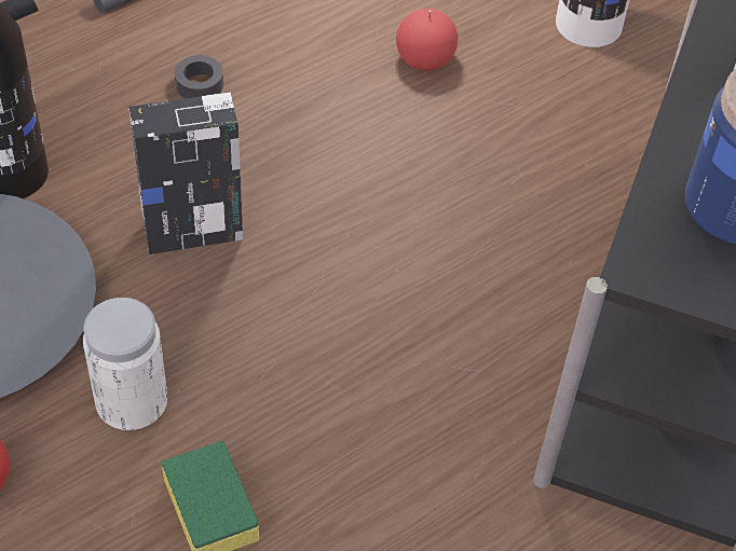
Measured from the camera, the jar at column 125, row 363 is 1183 mm away.
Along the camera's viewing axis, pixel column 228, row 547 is 1189 mm out.
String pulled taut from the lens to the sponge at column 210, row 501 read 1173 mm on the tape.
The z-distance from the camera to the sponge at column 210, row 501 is 1173 mm.
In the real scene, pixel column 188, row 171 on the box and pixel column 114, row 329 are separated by 188 mm, point to point.
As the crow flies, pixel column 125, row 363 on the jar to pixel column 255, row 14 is 554 mm.
